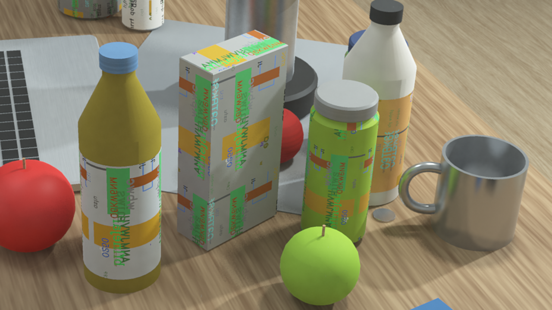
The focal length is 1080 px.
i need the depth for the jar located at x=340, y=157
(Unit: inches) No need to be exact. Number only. 37
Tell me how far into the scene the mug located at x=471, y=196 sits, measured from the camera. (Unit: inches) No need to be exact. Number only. 38
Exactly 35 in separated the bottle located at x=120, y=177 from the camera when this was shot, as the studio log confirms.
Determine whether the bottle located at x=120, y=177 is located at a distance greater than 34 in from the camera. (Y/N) Y
